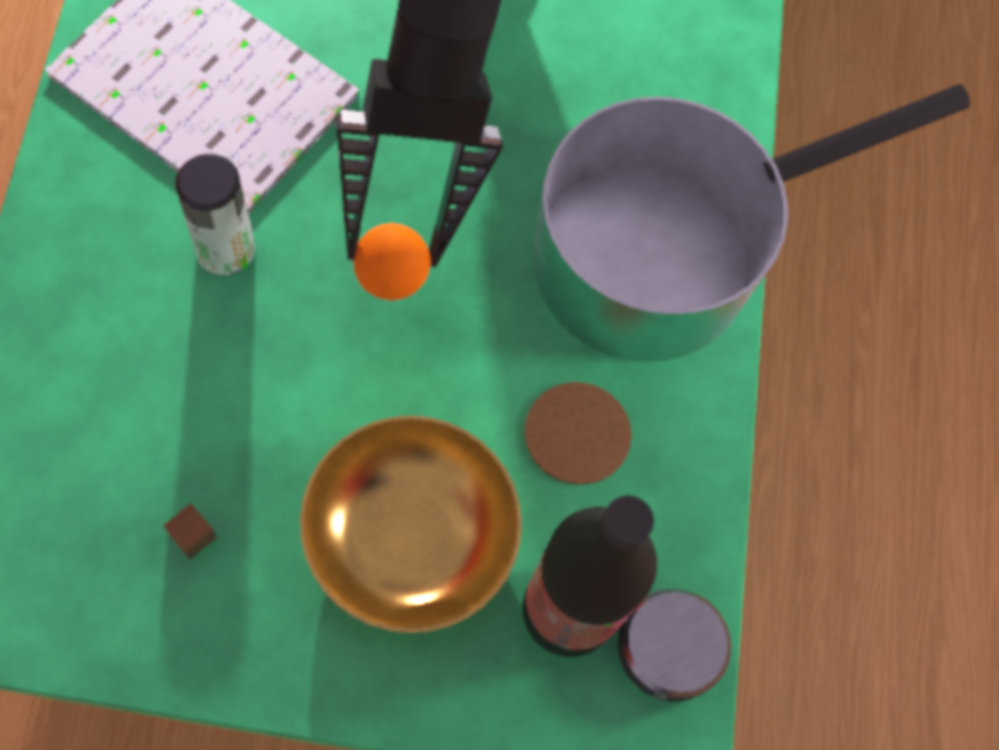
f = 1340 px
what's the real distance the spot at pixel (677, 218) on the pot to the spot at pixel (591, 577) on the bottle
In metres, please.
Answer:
0.451 metres
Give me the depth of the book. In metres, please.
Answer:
1.266 metres
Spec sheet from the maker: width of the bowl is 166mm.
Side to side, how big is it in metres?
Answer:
0.166 metres
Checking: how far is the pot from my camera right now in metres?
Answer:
1.162 metres
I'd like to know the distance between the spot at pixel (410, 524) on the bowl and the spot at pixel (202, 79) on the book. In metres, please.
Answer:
0.447 metres
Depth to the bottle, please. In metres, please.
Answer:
0.84 metres
